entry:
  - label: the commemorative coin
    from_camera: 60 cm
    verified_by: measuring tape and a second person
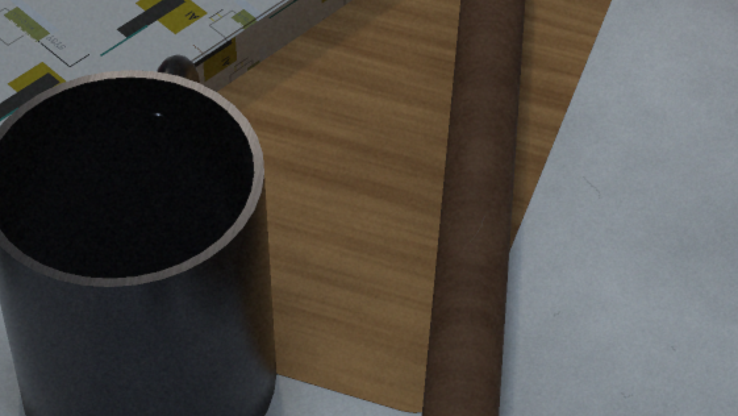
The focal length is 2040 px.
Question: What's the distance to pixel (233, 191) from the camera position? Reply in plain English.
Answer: Approximately 65.6 cm.

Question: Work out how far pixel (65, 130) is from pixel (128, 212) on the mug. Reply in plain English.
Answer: It's about 5 cm.

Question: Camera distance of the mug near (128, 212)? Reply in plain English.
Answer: I'd estimate 68.6 cm.

